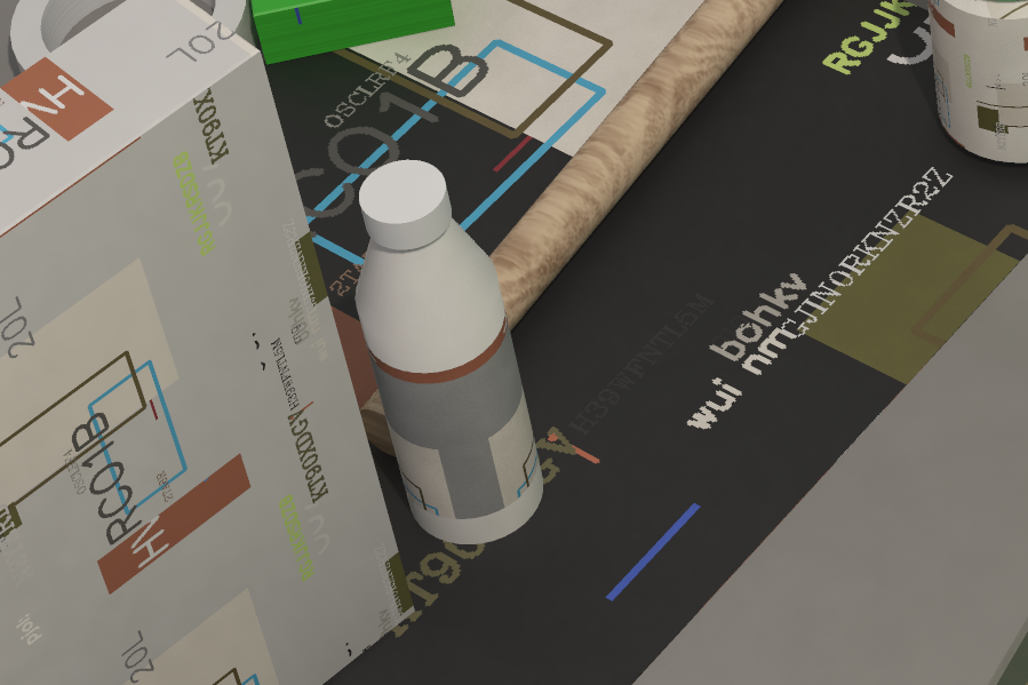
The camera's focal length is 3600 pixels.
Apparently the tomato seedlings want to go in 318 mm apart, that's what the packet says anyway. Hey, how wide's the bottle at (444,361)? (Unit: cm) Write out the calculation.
Depth ≈ 126.0 cm
Endpoints: (373, 367), (510, 335)
Apparent size = √((510 - 373)² + (367 - 335)²) = 141 px
Actual size = depth · apparent size / focal length = 126.0 · 141 / 3600 = 4.9 cm
